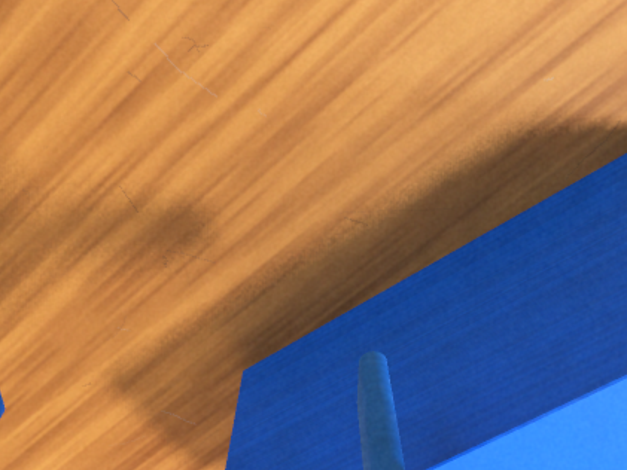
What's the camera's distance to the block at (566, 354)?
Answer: 138 millimeters.
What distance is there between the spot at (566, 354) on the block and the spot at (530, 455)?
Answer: 24 millimeters.
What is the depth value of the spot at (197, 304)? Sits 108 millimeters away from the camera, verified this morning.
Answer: 108 millimeters.
